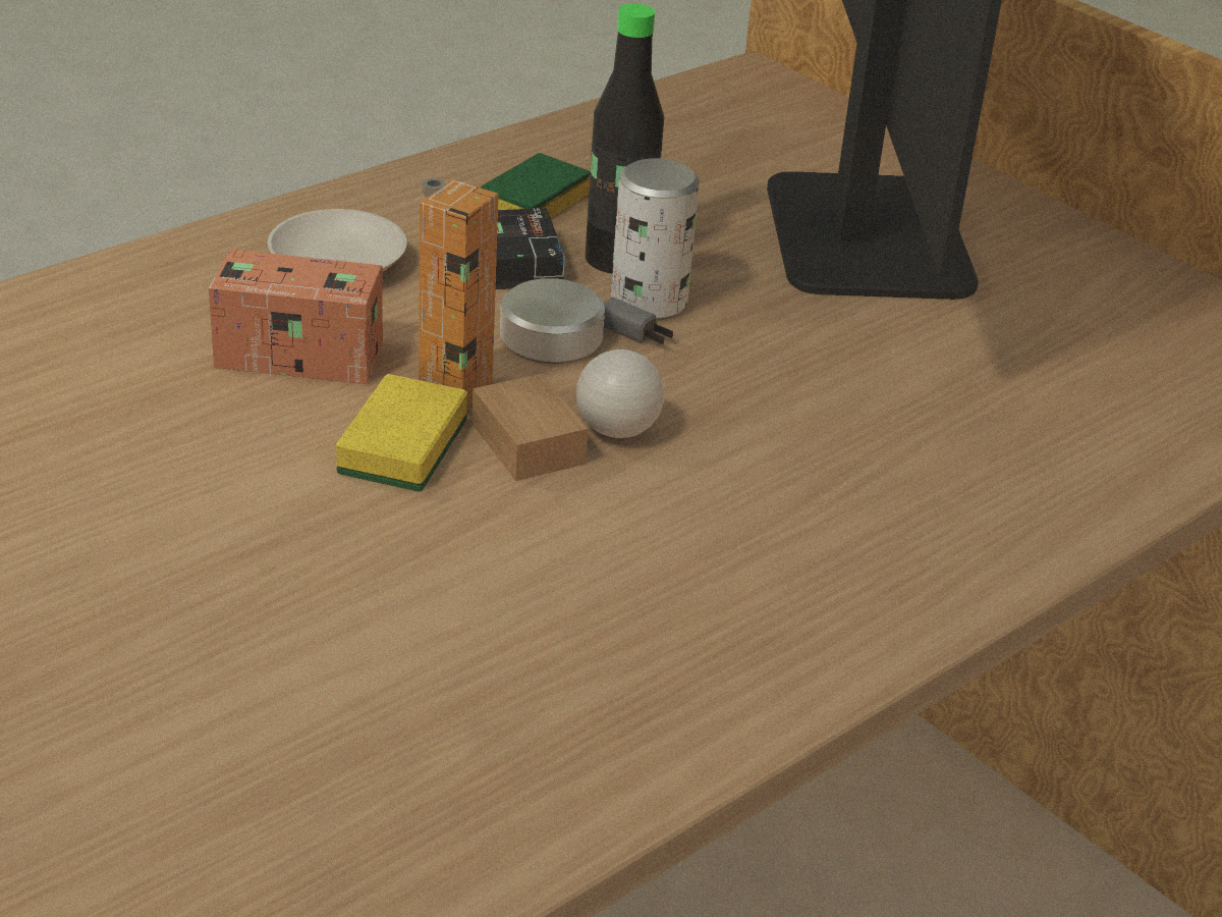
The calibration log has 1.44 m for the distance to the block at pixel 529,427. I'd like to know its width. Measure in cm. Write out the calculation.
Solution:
Distance from the camera = 144.0 cm (given)
Endpoints: (482, 437), (575, 415)
Apparent span = sqrt((575 - 482)^2 + (437 - 415)^2) = 96 px
Focal length: about 1920 px
Real span = distance from the camera * apparent span / focal length = 144.0 * 96 / 1920 = 7.2 cm
